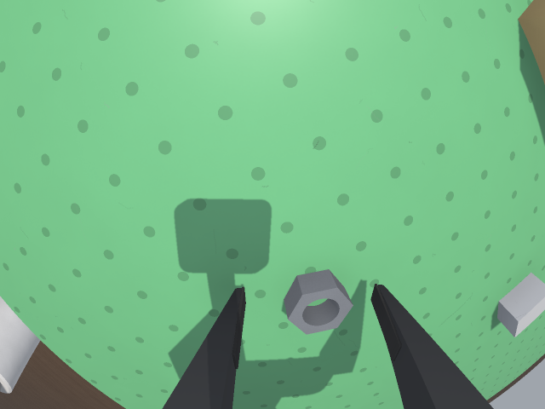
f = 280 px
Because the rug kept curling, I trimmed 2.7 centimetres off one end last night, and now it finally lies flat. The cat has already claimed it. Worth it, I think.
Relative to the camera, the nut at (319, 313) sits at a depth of 15.7 centimetres.
